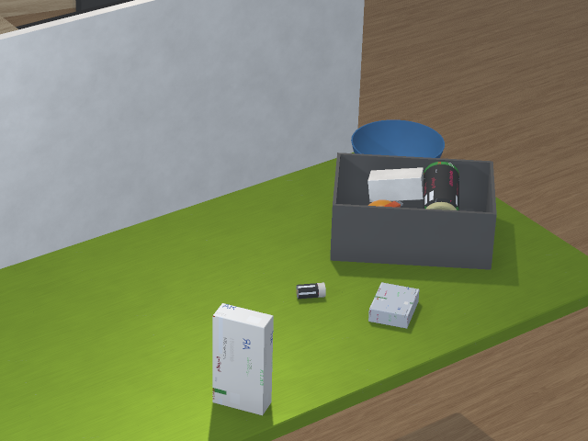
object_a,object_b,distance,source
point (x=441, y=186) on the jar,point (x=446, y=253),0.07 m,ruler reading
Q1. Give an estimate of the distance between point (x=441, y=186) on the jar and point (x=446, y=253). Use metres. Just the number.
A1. 0.07

